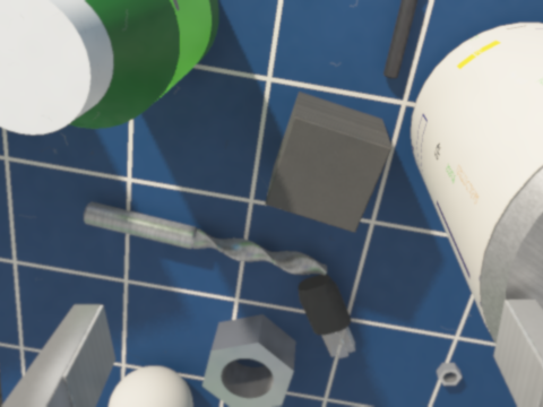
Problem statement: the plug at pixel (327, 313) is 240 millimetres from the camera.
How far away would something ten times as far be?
Going by the figure you gave, it's 2400 millimetres.

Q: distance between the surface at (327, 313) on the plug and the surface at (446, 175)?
Straight line: 111 millimetres.

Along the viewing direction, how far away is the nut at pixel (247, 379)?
The depth is 266 millimetres.

